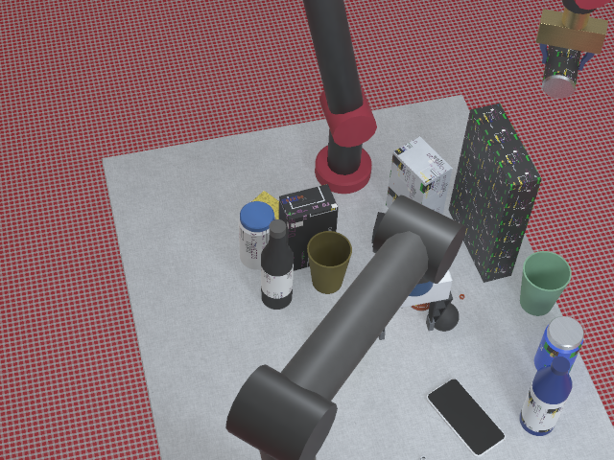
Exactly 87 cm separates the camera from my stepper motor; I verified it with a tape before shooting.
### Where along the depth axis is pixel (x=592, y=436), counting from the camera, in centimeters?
approximately 204 cm

